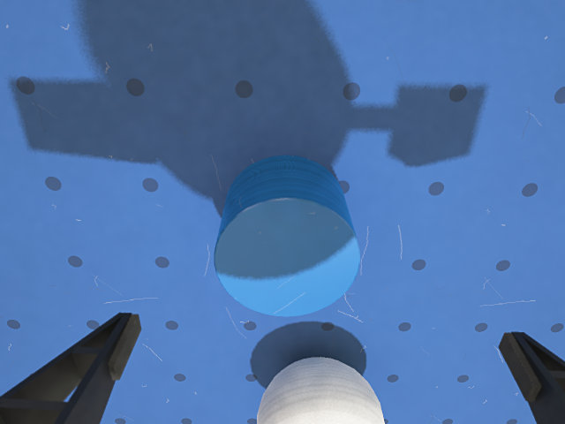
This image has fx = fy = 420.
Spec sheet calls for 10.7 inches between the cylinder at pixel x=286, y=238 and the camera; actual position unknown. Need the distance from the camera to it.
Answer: Depth: 6 inches.
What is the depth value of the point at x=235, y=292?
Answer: The camera is 6.5 inches from the point at x=235, y=292.
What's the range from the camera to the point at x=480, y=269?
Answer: Around 8.4 inches.
